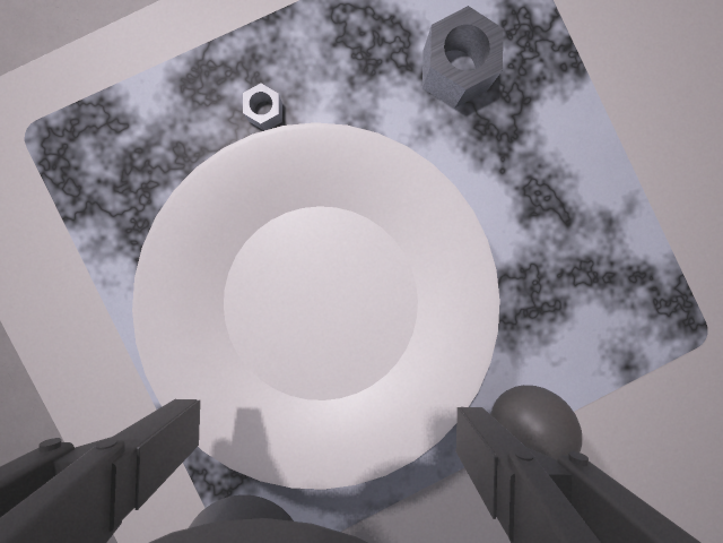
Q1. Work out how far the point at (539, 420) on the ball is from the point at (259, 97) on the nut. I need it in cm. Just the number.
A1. 22.2

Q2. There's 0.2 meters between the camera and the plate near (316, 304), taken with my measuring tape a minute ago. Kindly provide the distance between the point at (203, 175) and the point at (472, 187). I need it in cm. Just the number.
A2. 15.8

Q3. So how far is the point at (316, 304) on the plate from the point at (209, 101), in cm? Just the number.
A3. 13.9

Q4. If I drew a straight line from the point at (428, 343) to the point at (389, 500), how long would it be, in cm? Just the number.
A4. 10.1

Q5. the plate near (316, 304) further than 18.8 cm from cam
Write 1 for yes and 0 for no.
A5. 1

